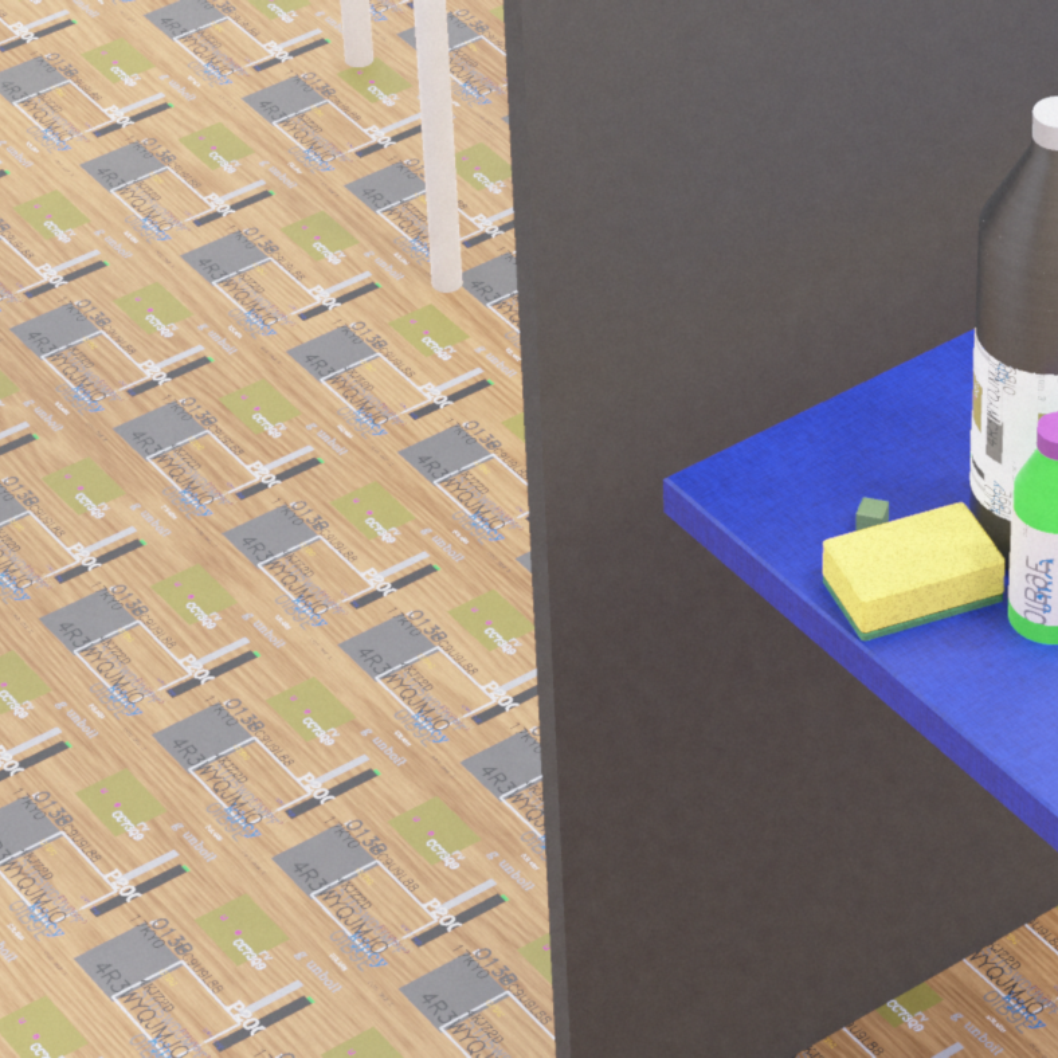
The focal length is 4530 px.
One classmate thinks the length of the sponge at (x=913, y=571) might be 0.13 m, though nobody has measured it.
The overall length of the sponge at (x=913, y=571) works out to 0.1 m.
